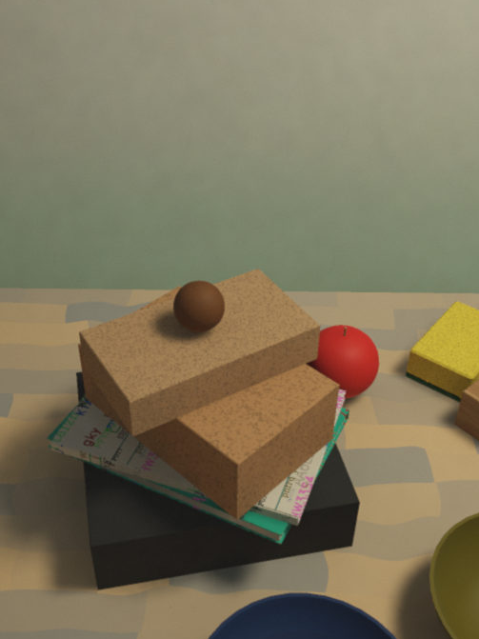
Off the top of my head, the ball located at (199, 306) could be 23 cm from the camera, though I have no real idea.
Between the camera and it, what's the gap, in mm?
594 mm.

